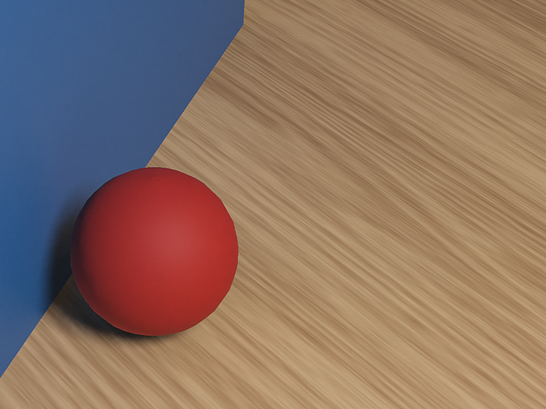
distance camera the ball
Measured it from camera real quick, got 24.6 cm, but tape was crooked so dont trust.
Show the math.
Real size: about 4.8 cm
Opposite edges: (70, 251), (238, 251)
Size in the image = 238 - 70 = 168 px
Focal length: about 1620 px
Distance = focal length * real size / size in the image = 1620 * 4.8 / 168 = 46.3 cm
